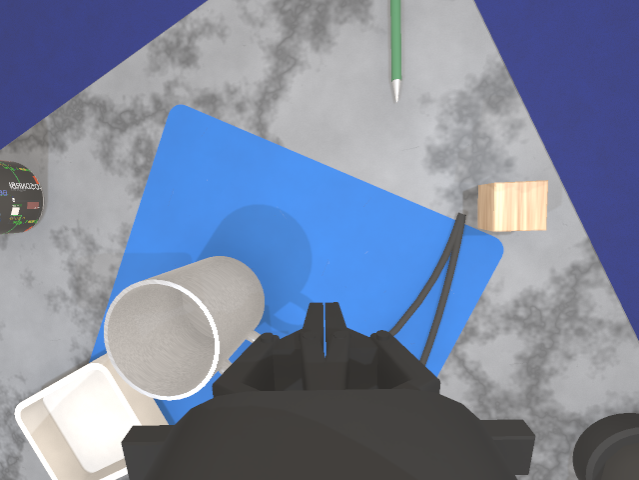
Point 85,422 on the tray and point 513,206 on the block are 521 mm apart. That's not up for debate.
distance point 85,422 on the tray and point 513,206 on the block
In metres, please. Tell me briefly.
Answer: Straight line: 0.521 m.
